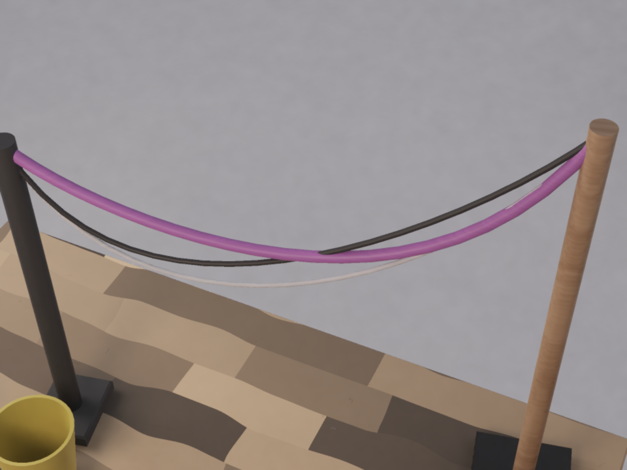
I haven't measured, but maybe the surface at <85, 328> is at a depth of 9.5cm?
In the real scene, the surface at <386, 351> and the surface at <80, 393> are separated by 110.5cm, point to point.
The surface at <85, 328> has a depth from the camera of 107.8cm.
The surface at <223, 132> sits 254.6cm from the camera.
